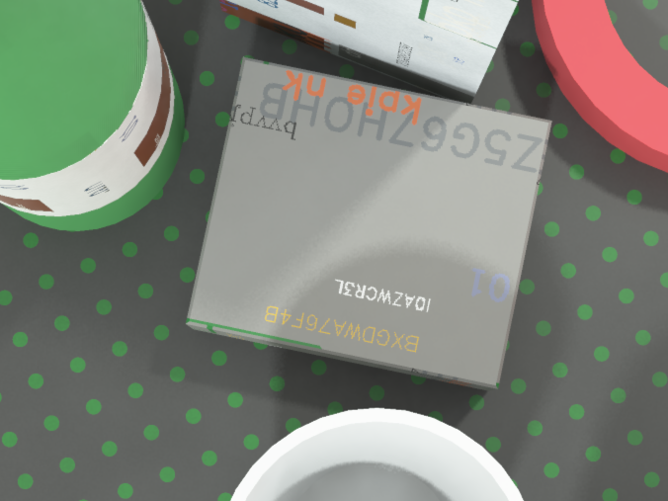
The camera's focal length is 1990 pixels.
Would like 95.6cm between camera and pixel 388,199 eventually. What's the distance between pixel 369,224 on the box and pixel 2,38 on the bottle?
They're about 17.1cm apart.

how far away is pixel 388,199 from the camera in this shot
Maybe 51.8cm.

